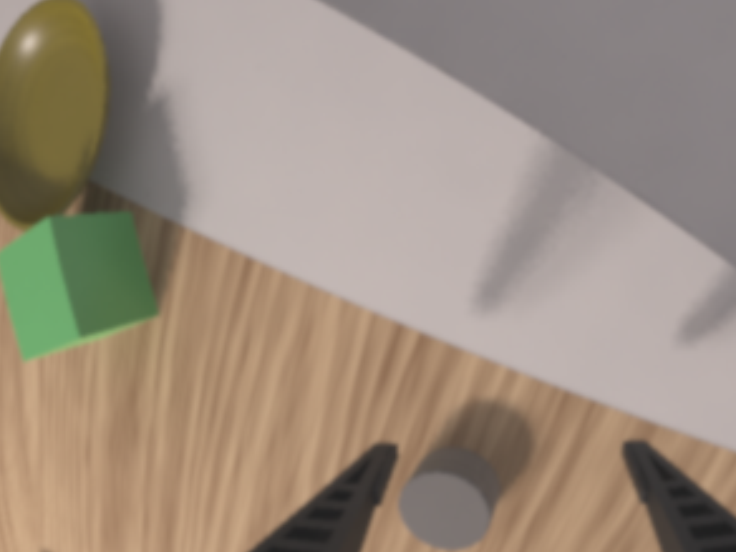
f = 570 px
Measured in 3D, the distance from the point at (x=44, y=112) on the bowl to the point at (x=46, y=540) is 260 mm.
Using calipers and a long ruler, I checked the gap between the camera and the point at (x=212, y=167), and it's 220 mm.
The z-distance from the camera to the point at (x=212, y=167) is 220 mm.
